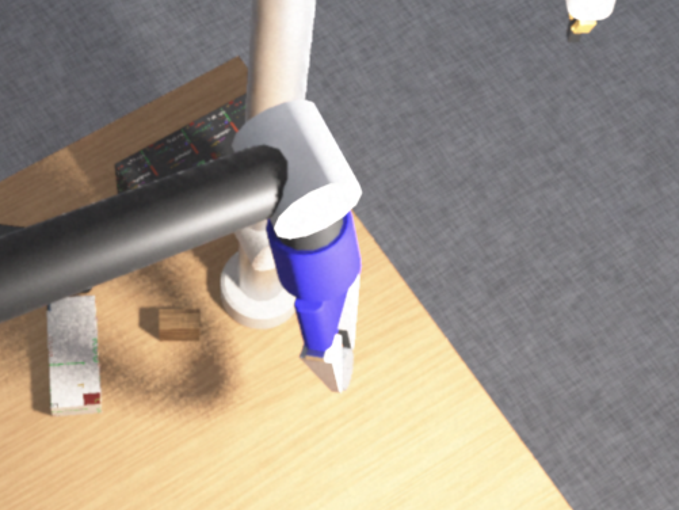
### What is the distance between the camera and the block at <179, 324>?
1.8 meters

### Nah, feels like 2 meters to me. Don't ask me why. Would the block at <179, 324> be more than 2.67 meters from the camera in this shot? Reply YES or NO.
NO

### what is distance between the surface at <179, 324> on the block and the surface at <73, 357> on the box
0.11 meters

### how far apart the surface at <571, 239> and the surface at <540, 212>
0.07 meters

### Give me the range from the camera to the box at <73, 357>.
1.78 meters

